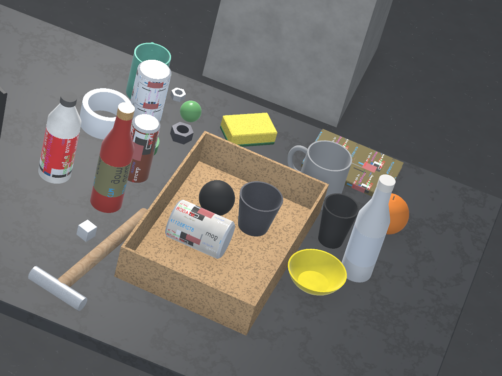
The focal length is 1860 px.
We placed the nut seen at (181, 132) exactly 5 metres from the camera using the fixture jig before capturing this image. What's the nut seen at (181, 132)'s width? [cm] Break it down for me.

Distance from the camera ≈ 500.0 cm (your figure)
Opposite edges: (170, 130), (192, 135)
Apparent size = √((192 − 170)² + (135 − 130)²) = 23 px
Actual size = distance from the camera × apparent size ÷ focal length = 500.0 × 23 ÷ 1860 = 6.2 cm
